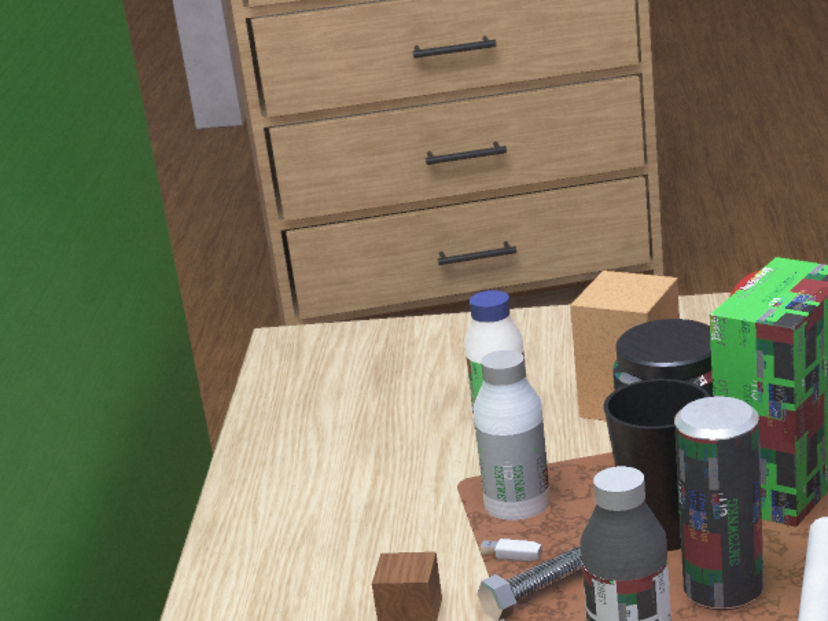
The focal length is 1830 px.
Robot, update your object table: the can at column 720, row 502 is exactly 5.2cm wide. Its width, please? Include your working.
Actual size ≈ 5.2 cm (from the question)
There's nothing to calculate: the width is 5.2 cm.
